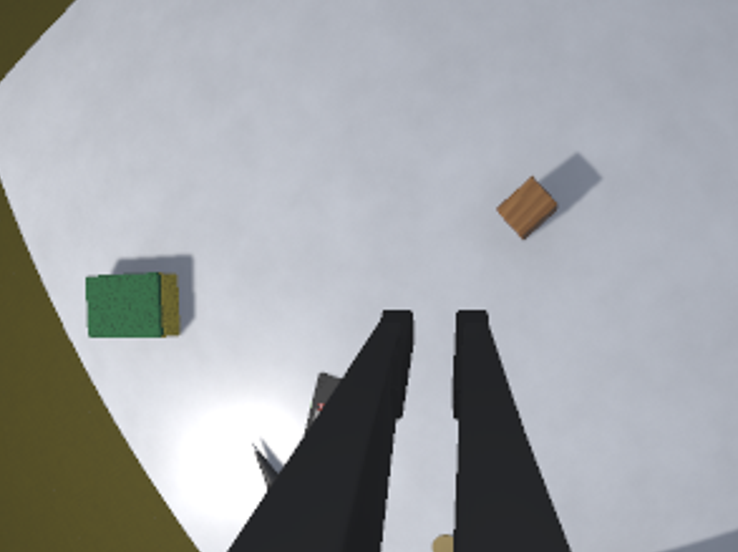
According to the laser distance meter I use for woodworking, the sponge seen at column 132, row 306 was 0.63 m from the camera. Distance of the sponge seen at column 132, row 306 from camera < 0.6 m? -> no
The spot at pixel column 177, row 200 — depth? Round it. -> Depth: 0.66 m.
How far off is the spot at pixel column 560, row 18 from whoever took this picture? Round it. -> The camera is 0.56 m from the spot at pixel column 560, row 18.
